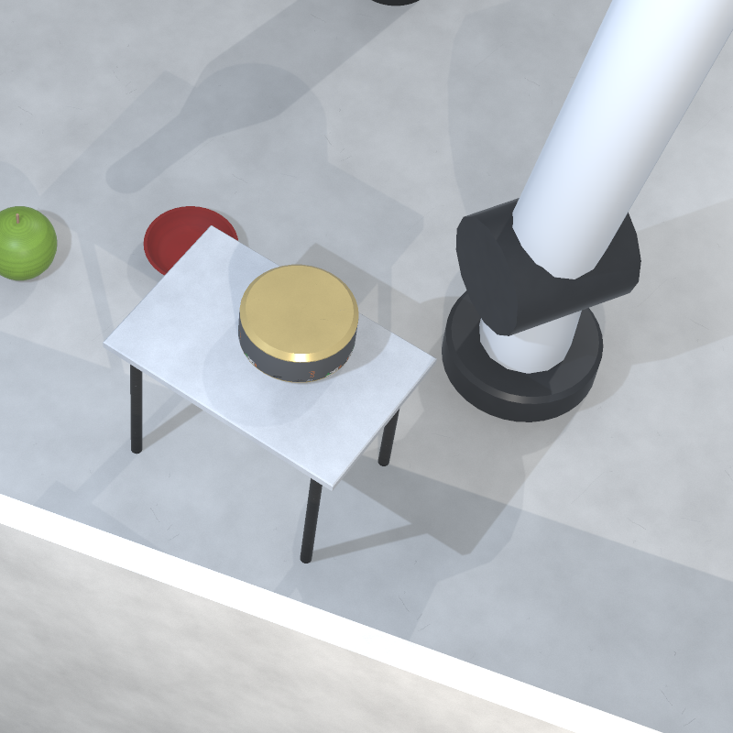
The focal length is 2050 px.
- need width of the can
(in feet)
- Around 0.3 feet.
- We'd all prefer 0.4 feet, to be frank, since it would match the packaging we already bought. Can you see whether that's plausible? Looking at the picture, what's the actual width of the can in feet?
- Around 0.3 feet.
